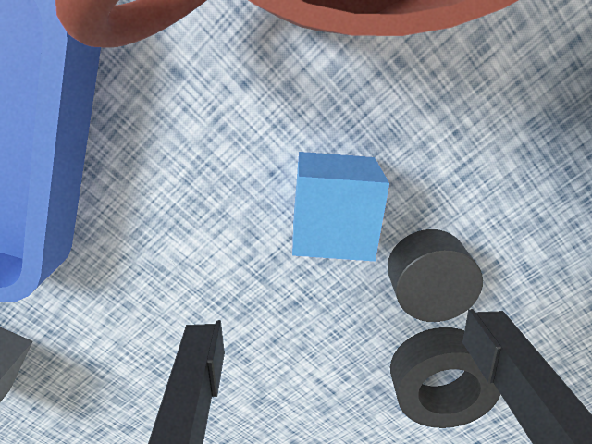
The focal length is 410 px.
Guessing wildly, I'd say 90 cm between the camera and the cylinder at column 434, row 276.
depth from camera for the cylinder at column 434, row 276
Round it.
Its depth is about 18 cm.
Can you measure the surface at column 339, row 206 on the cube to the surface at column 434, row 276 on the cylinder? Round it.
I'd say 6 cm.
